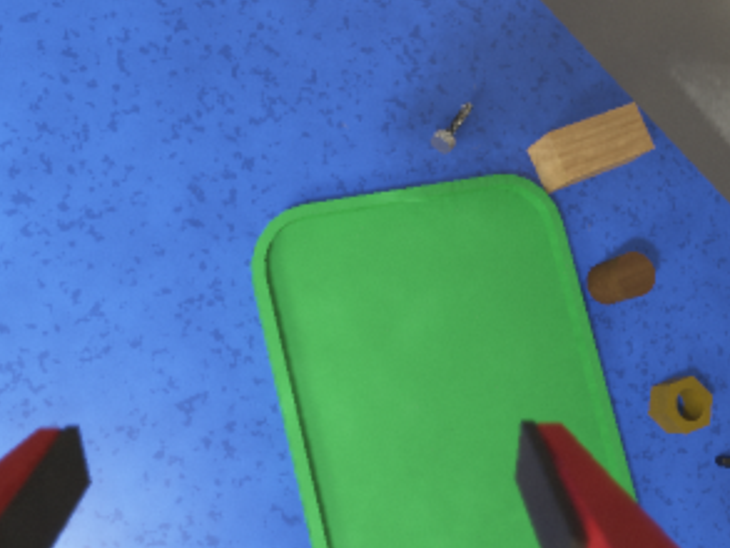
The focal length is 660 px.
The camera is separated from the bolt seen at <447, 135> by 40.9 centimeters.
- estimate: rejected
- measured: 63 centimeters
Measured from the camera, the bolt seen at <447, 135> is 63 centimeters away.
